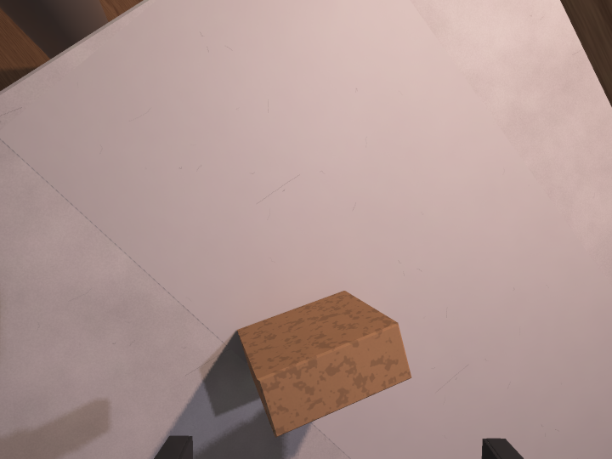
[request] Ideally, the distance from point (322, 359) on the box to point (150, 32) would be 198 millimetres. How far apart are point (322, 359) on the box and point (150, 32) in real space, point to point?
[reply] Measured point to point, point (322, 359) on the box and point (150, 32) are 172 millimetres apart.
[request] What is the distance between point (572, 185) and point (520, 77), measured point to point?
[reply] A straight line from point (572, 185) to point (520, 77) would be 81 millimetres long.
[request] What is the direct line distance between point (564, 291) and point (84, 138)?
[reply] A straight line from point (564, 291) to point (84, 138) would be 306 millimetres long.
